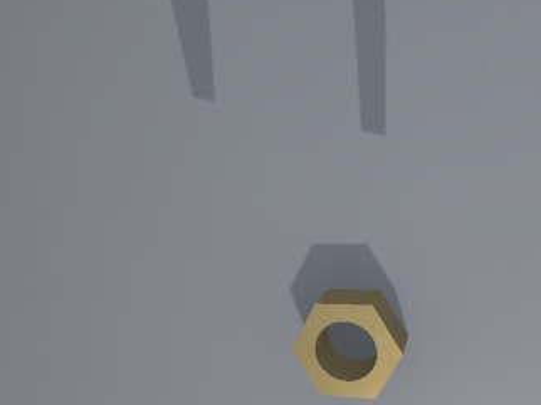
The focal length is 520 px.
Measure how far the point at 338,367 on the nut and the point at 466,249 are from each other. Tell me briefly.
Approximately 5.8 cm.
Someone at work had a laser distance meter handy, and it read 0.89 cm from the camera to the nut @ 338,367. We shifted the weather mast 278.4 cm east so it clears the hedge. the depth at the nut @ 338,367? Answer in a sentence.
It looks closer to 17.3 cm, so I'd double-check that 0.89 cm.
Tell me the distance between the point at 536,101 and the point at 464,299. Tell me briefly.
Roughly 6.5 cm in a straight line.
